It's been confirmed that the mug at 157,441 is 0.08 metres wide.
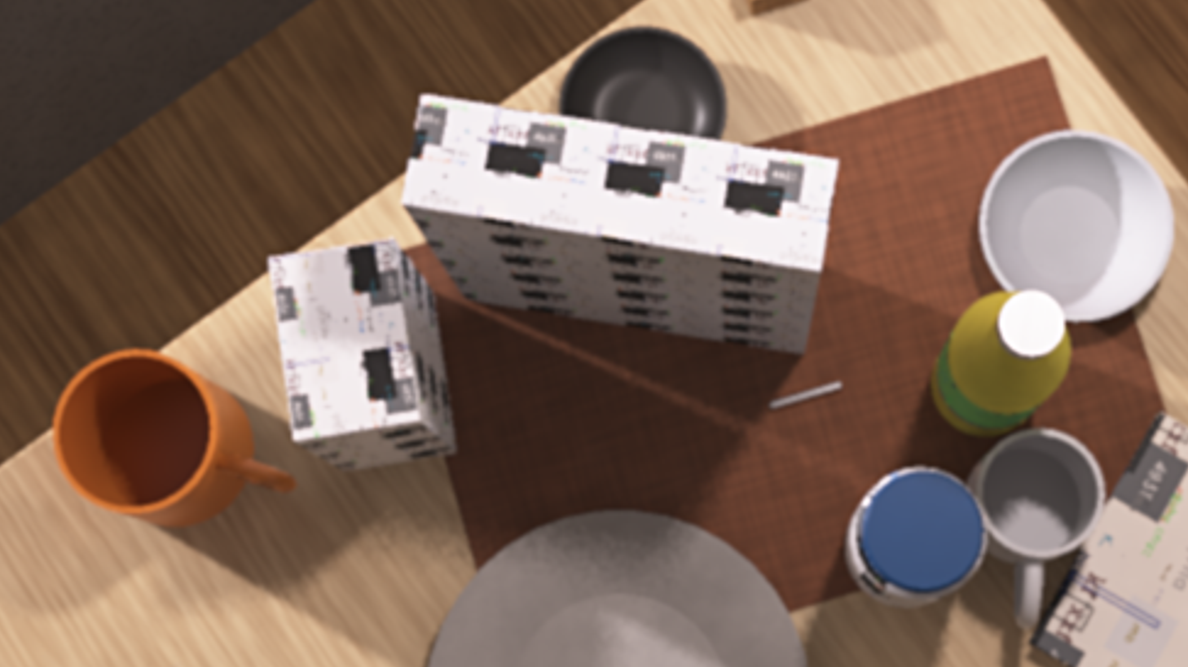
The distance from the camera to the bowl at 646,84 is 1.22 metres.
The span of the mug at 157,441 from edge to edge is 0.08 metres.
